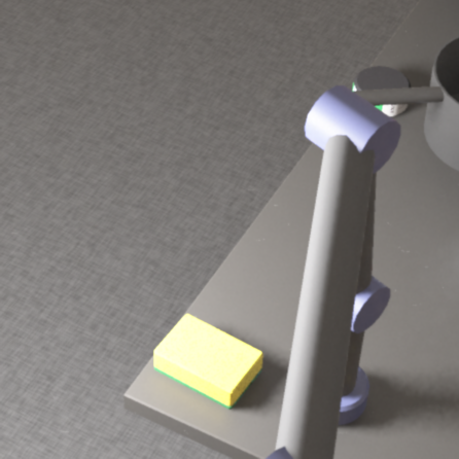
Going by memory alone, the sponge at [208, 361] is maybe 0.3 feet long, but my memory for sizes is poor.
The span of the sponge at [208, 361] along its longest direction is 0.4 feet.
